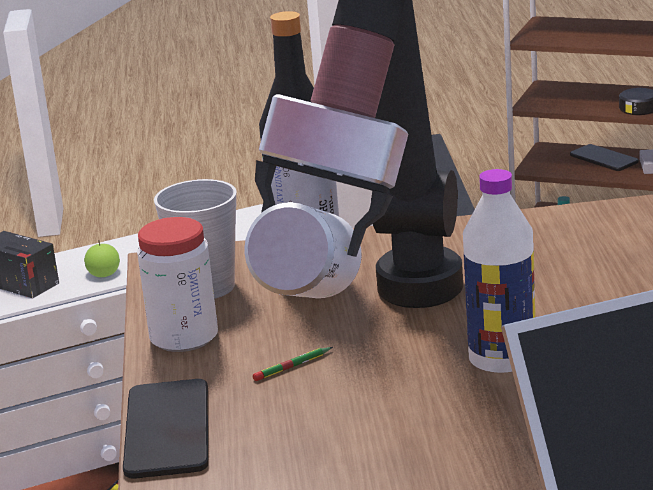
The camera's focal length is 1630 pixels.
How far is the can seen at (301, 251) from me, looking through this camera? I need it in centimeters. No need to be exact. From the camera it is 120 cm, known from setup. 120 cm
